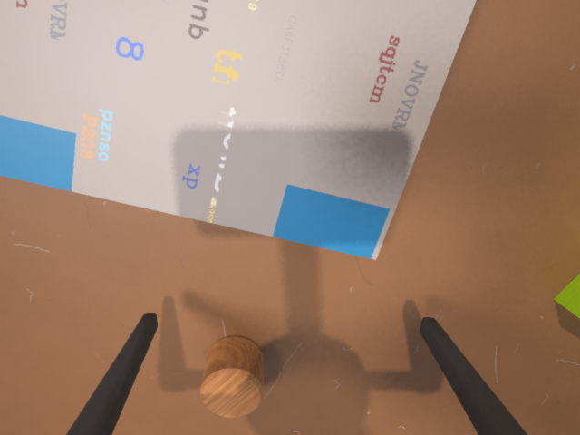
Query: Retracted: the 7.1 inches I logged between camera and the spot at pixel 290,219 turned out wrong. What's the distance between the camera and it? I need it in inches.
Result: 5 inches
